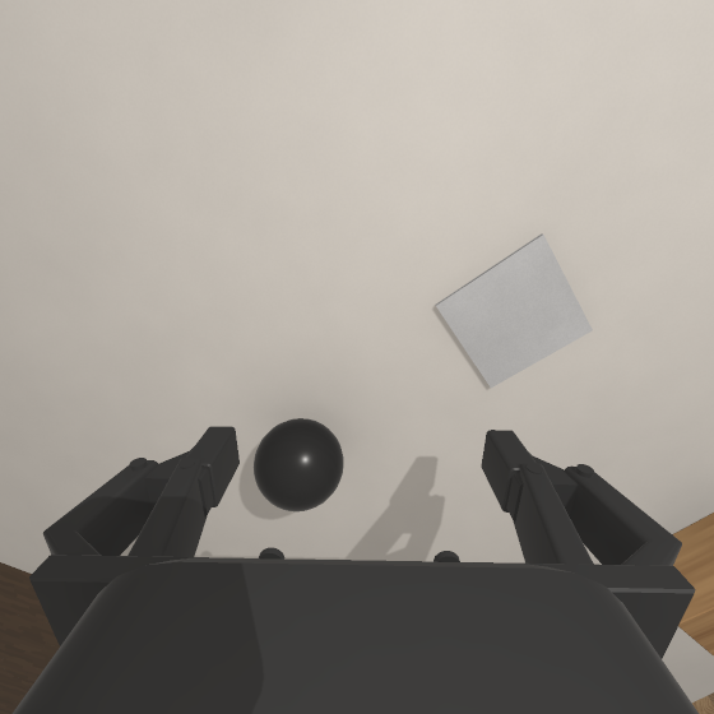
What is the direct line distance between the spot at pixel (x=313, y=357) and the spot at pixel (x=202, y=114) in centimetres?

9.9 centimeters

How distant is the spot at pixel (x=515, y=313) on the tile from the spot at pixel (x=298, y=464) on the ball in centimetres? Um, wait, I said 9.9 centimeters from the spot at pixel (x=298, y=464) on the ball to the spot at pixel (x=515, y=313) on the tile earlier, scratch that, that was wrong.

10.8 centimeters

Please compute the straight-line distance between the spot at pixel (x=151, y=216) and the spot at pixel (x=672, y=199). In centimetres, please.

19.6 centimeters

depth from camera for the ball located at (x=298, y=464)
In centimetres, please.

13.9 centimeters

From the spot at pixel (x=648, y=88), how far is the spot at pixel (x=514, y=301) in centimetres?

7.8 centimeters

